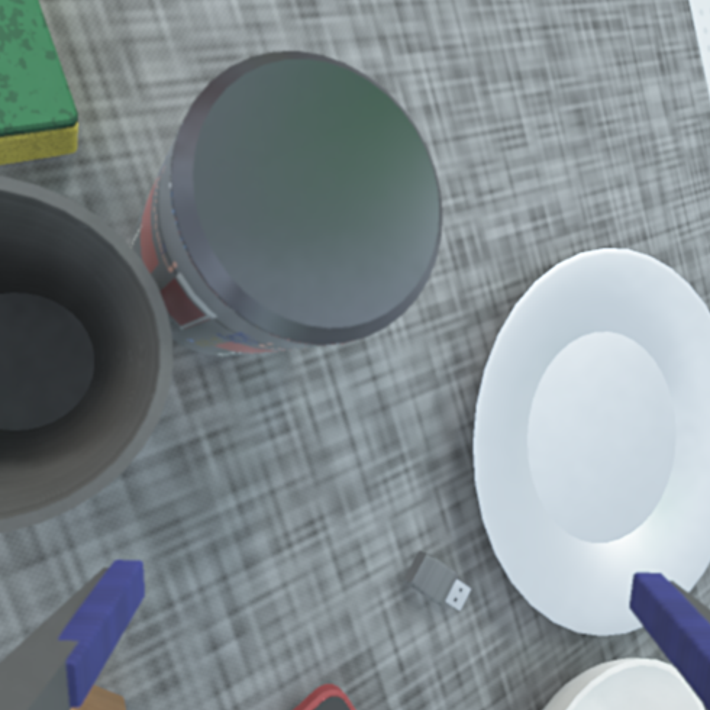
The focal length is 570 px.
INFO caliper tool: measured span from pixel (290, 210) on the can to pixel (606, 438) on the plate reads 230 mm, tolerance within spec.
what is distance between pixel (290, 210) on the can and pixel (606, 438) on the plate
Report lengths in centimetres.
23 cm, going by the figure you gave.
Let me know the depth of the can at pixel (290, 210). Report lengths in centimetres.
11.7 cm from the camera.
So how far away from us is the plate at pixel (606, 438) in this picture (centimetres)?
Depth: 28.7 cm.
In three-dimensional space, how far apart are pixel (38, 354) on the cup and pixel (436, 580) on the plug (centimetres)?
17.2 cm
